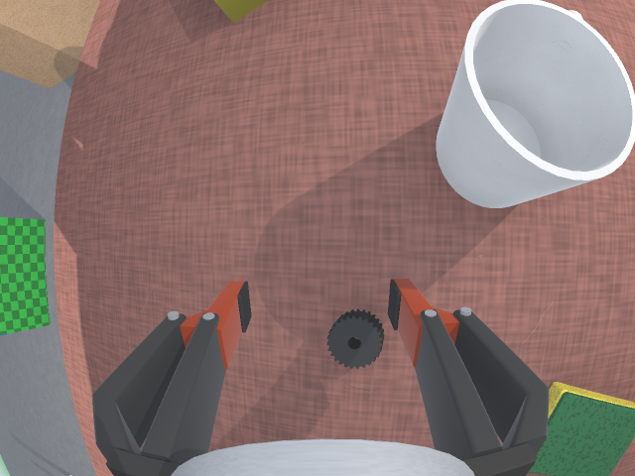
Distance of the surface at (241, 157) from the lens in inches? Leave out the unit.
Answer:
8.7
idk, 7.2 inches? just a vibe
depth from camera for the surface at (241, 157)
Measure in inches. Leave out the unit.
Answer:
8.7
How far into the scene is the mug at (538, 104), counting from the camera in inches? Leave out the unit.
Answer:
5.7
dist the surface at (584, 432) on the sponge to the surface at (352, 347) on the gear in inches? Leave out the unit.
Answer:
7.2
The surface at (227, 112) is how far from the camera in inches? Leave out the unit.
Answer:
8.8
